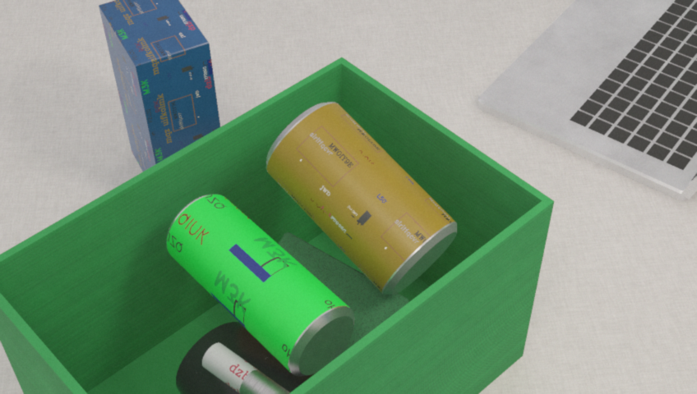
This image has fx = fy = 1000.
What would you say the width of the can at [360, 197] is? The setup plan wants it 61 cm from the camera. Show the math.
Distance ≈ 64.7 cm
Edges: (323, 231), (394, 160)
Span in pixels = √((394 - 323)² + (231 - 160)²) = 100 px
True span = distance × span in pixels / focal length = 64.7 × 100 / 1000 = 6.5 cm
